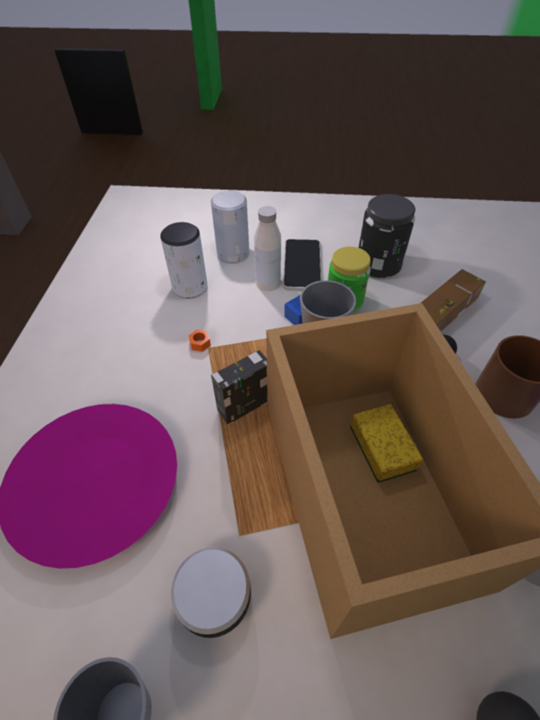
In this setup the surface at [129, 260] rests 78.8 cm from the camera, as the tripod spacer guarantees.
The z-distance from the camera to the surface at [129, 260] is 78.8 cm.
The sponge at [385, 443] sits 51.4 cm from the camera.
